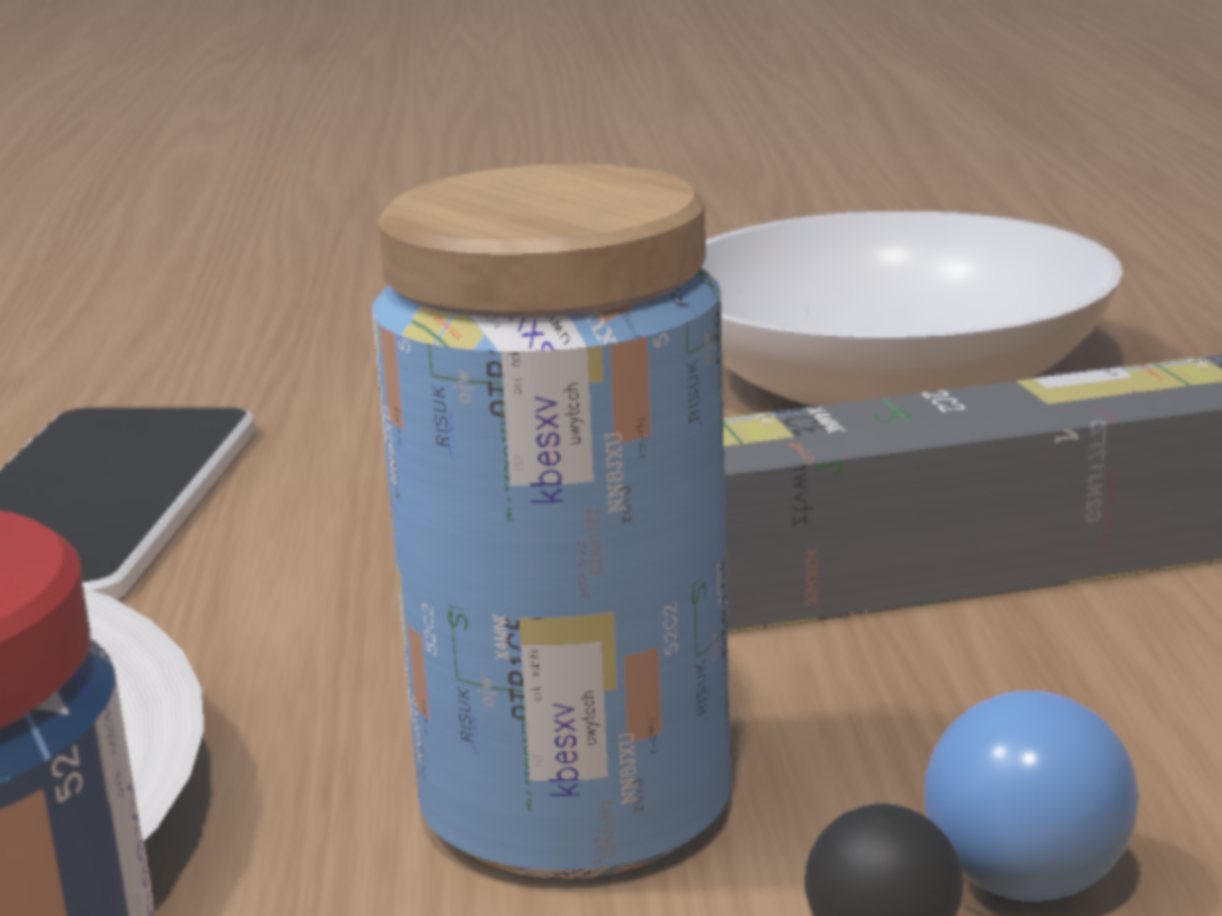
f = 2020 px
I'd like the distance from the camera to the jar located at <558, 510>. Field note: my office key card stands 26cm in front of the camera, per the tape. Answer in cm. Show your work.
Physical span ≈ 15.0 cm
Endpoints: (544, 165), (560, 877)
Span in the image = √((560 - 544)² + (877 - 165)²) = 712 px
Distance from the camera = focal length · physical span / span in the image = 2020 · 15.0 / 712 = 42.6 cm
